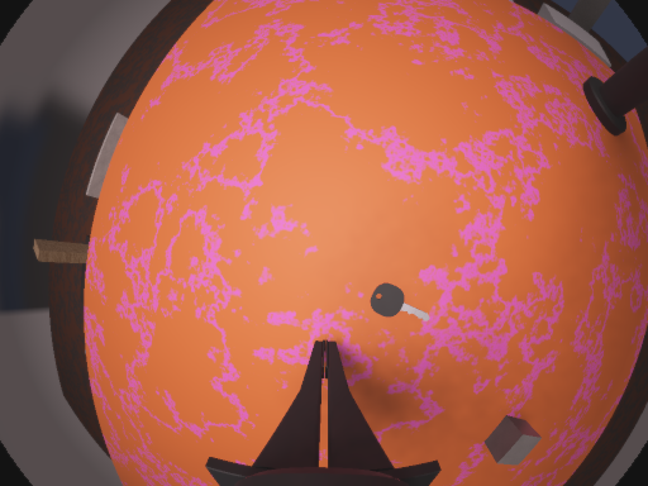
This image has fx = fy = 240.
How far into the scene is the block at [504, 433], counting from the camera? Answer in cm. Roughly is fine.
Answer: 12
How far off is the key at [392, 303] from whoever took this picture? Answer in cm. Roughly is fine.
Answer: 16
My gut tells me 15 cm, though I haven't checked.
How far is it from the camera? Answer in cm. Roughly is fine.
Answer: 16
